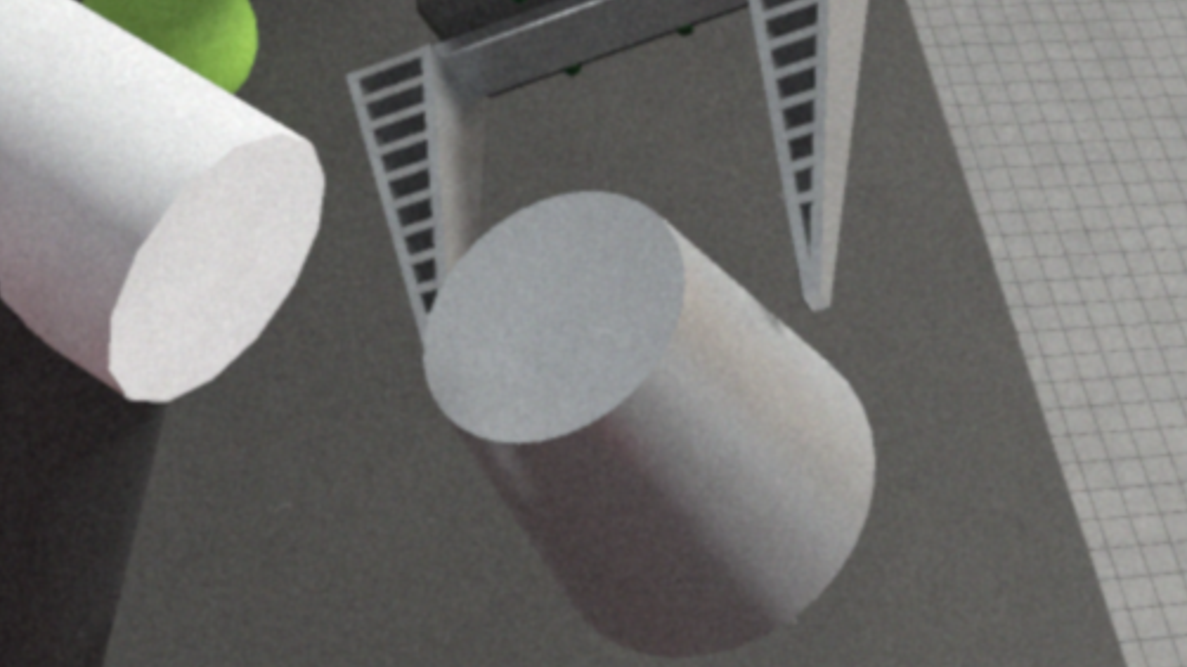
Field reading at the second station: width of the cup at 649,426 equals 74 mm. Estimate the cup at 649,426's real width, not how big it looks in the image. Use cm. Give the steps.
True span = 7.4 cm (as stated)
So the width is 7.4 cm.
